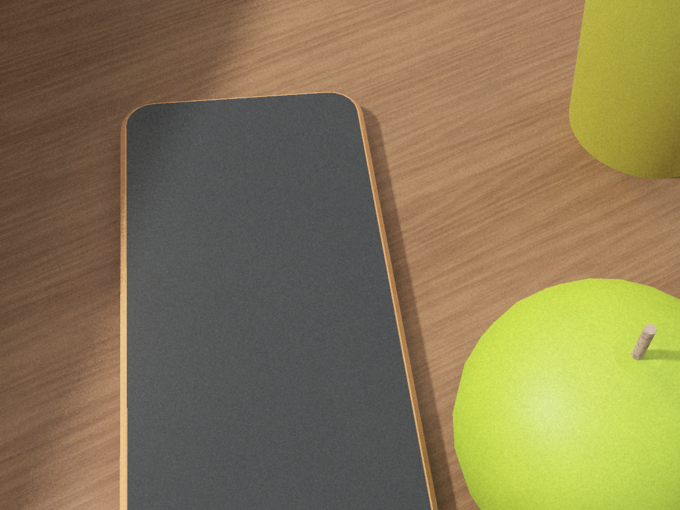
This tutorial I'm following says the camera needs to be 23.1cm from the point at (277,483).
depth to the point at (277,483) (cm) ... 25.8
